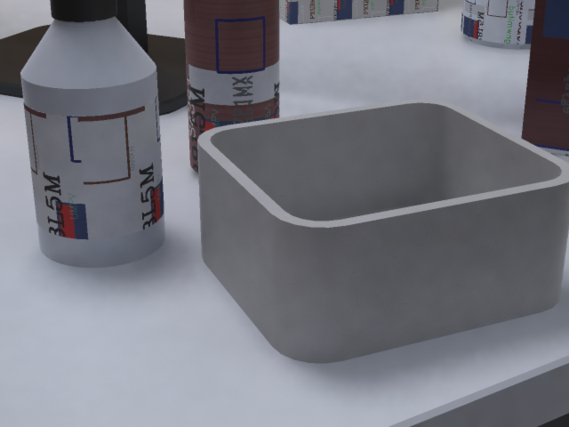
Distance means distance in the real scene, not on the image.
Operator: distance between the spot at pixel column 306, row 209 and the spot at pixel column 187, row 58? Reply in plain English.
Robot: A string stretched from the spot at pixel column 306, row 209 to the spot at pixel column 187, row 58 would measure 11.6 centimetres.
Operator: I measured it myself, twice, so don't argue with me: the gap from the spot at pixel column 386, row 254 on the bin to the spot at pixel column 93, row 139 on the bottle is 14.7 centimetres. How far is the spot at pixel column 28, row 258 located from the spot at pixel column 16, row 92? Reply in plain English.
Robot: The straight-line distance between the spot at pixel column 28, row 258 and the spot at pixel column 16, row 92 is 26.3 centimetres.
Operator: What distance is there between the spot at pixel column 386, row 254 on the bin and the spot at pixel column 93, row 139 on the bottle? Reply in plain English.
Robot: As the crow flies, the spot at pixel column 386, row 254 on the bin to the spot at pixel column 93, row 139 on the bottle is 14.7 centimetres.
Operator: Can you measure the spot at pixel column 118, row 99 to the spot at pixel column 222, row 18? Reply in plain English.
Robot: The Euclidean distance from the spot at pixel column 118, row 99 to the spot at pixel column 222, row 18 measures 10.6 centimetres.
